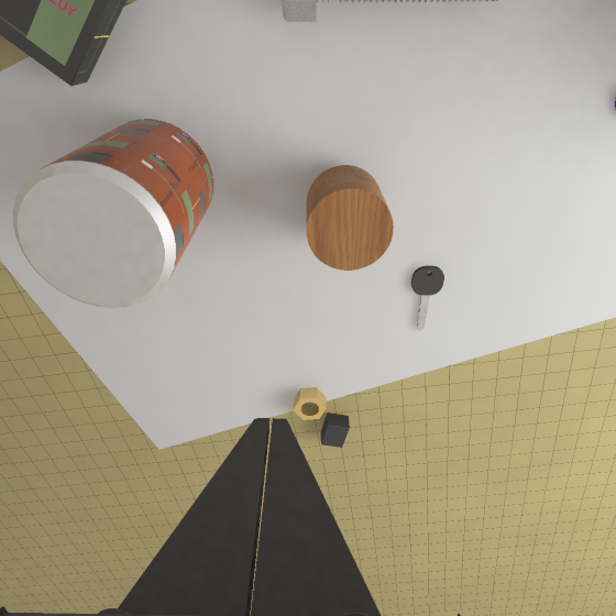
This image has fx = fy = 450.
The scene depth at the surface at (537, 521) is 0.508 metres.
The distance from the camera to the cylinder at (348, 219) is 0.264 metres.
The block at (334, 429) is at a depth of 0.406 metres.
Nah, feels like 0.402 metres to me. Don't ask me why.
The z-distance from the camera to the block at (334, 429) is 0.406 metres.
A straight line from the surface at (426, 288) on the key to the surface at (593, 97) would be 0.157 metres long.
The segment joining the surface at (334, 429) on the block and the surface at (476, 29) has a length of 0.315 metres.
